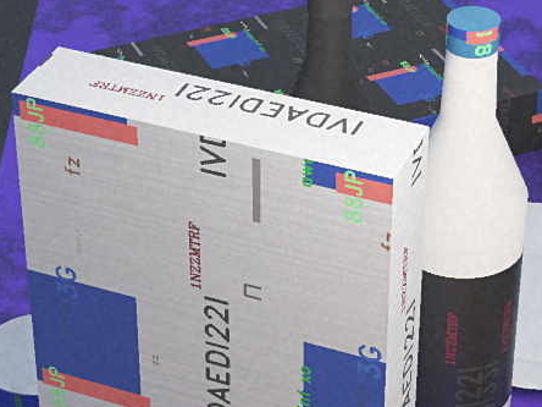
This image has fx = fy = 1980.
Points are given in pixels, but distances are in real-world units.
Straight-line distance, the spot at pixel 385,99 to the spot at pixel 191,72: 15.5 centimetres.
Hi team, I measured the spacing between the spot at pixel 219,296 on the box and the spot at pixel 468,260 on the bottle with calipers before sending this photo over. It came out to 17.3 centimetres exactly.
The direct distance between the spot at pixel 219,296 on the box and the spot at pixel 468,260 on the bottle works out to 17.3 centimetres.
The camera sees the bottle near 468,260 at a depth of 113.4 centimetres.
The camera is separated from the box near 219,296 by 103.3 centimetres.
